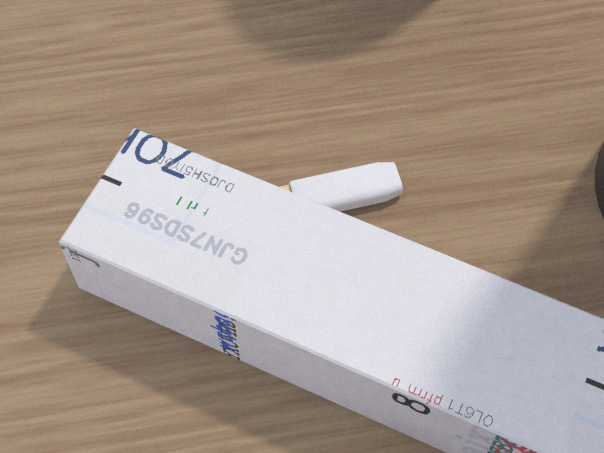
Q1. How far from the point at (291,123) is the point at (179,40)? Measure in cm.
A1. The distance is about 6 cm.

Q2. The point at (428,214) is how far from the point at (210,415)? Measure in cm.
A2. ~10.7 cm

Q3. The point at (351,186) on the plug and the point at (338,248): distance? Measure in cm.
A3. Approximately 4.8 cm.

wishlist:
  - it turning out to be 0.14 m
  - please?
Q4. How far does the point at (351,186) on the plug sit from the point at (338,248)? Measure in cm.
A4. It's about 4.8 cm.

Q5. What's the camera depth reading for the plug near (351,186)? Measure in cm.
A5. The camera is 36.9 cm from the plug near (351,186).

